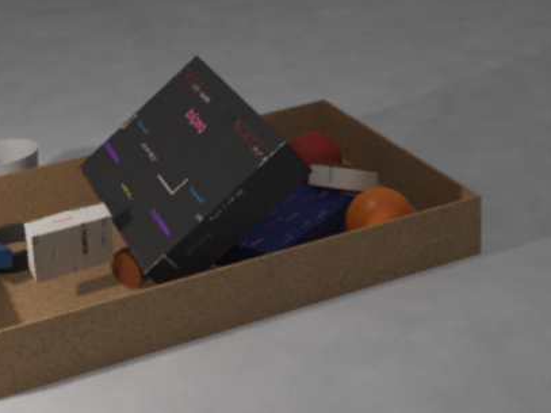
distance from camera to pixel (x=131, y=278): 47 inches.
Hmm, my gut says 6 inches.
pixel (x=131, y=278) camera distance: 47 inches.
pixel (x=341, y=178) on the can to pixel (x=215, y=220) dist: 9 inches.
